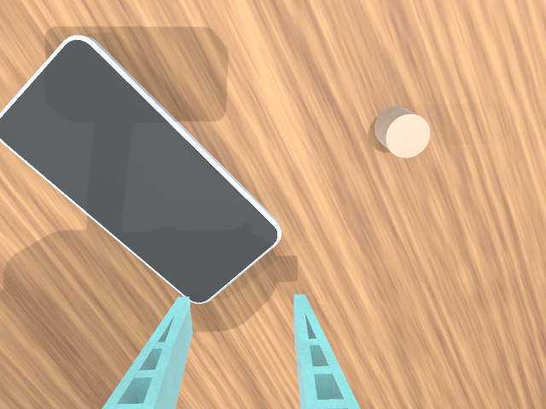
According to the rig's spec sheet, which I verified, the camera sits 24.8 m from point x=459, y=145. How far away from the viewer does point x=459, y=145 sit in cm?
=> That 24.8 m doesn't fit this picture. I'd estimate 24.8 centimeters.
